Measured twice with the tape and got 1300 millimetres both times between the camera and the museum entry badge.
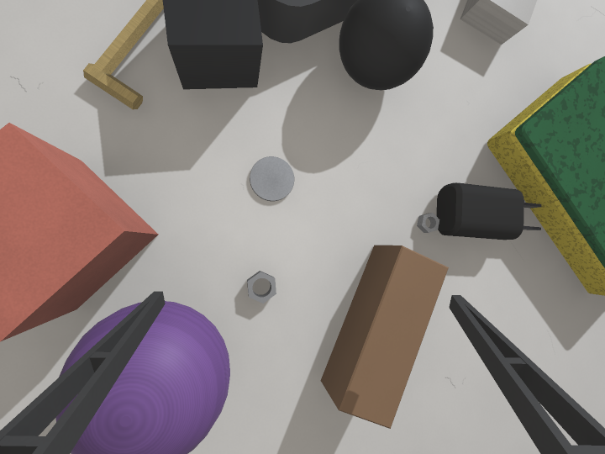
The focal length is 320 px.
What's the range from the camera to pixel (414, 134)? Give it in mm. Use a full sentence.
The z-distance from the camera to pixel (414, 134) is 177 millimetres.
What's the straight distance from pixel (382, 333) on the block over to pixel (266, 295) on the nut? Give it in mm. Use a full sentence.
From pixel (382, 333) on the block to pixel (266, 295) on the nut it is 54 millimetres.
